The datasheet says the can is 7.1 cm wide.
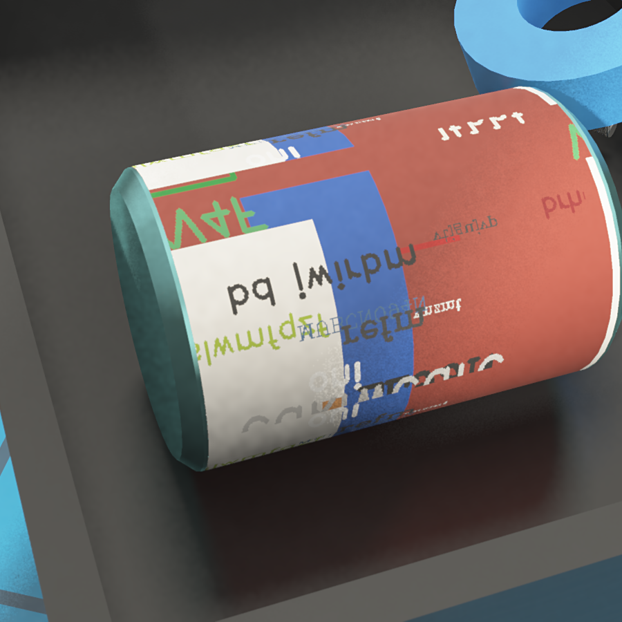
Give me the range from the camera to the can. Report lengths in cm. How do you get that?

Physical size = 7.1 cm, as given
Opposite edges: (340, 124), (411, 415)
Size in pixels = sqrt((411 - 340)**2 + (415 - 124)**2) = 300 px
Focal length ~ 1220 px
Depth = focal length * physical size / size in pixels = 1220 * 7.1 / 300 = 28.9 cm
